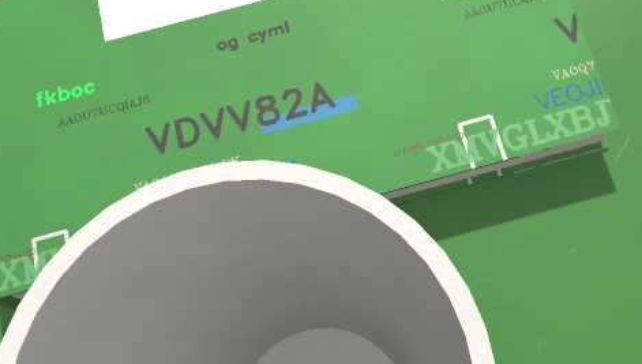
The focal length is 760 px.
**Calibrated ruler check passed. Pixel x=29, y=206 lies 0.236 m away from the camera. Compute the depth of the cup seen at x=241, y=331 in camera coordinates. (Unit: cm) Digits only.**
20.1

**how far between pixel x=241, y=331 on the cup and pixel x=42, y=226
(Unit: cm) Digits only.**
7.5

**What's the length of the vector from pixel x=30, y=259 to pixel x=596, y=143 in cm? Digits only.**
17.6

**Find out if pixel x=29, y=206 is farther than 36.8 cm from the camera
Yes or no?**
No

